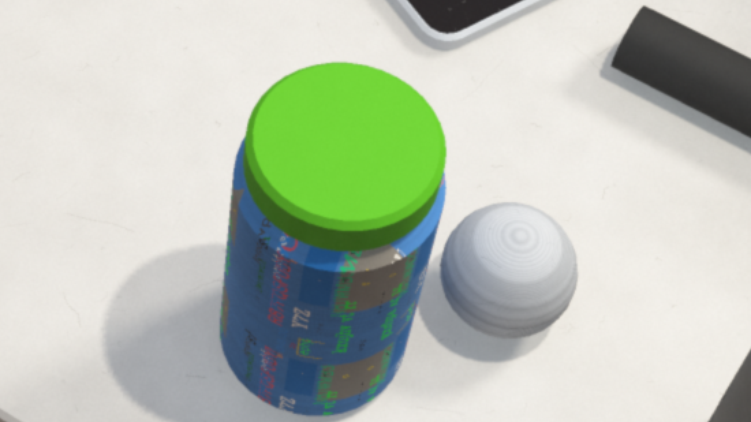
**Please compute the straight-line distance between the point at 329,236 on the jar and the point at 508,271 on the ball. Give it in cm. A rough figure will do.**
10 centimetres

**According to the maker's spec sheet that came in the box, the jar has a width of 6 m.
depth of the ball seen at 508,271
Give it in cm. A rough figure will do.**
59 centimetres

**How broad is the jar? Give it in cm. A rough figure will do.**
I think there's been a mix-up: it looks like 6 centimetres, not 6 m.

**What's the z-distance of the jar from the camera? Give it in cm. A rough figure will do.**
51 centimetres

